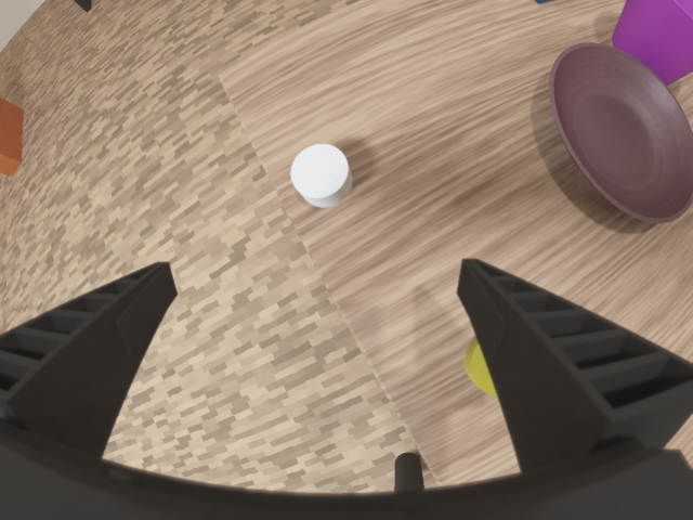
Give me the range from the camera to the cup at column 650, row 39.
Maybe 0.126 m.
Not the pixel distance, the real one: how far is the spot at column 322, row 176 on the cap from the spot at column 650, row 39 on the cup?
Straight line: 0.24 m.
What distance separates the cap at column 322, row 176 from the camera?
That's 0.167 m.
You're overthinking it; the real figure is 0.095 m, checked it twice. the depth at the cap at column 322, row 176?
0.095 m, as you mentioned.
